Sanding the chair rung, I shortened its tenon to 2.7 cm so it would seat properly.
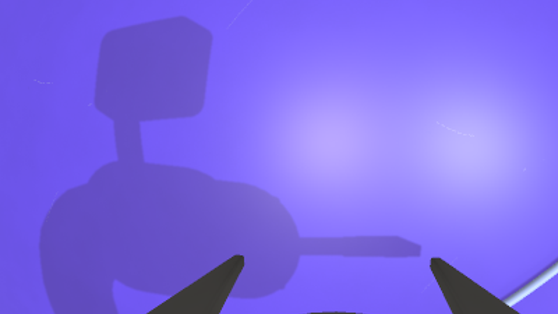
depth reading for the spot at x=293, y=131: 15.2 cm
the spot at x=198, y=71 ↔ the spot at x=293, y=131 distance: 5.4 cm
